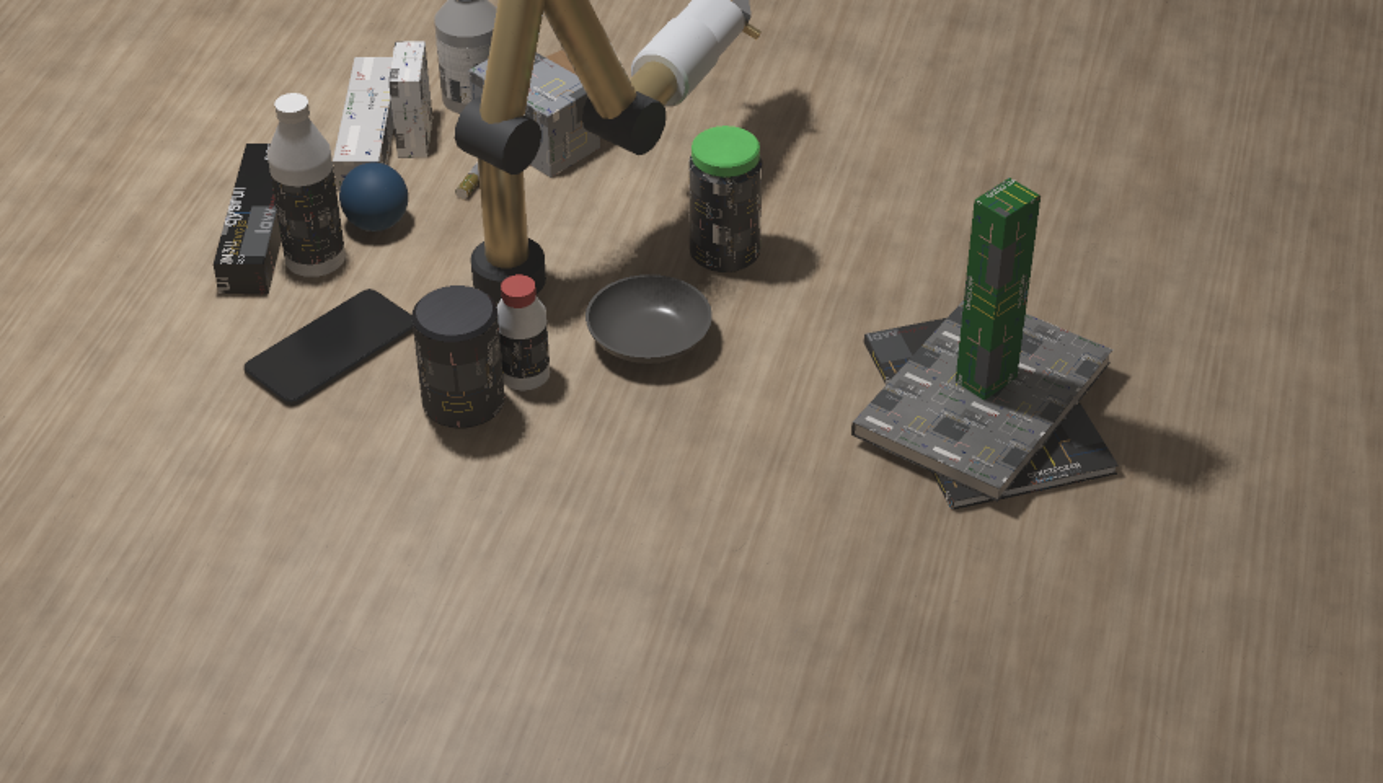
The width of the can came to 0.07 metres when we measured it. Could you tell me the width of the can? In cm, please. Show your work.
True size: about 7.0 cm (your figure)
There's nothing to calculate: the width is 7.0 cm.
